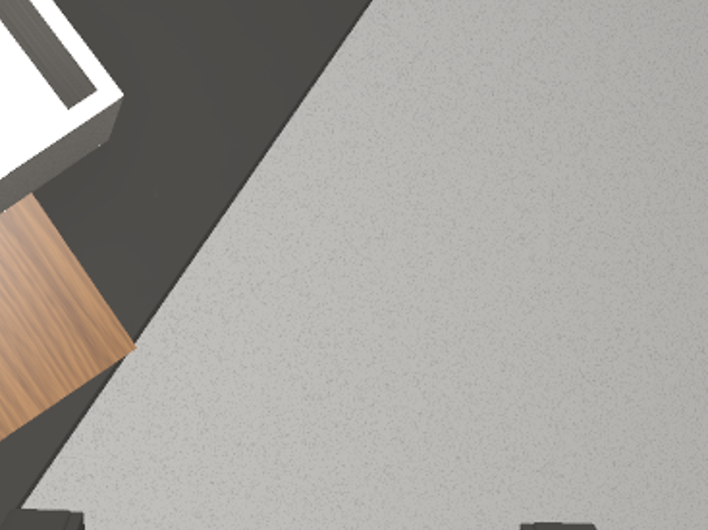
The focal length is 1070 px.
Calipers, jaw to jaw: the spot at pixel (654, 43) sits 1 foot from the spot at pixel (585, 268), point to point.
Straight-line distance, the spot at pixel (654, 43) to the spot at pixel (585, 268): 1 foot.
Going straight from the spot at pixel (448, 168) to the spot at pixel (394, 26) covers 0.6 feet.
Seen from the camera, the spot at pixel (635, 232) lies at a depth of 4.3 feet.
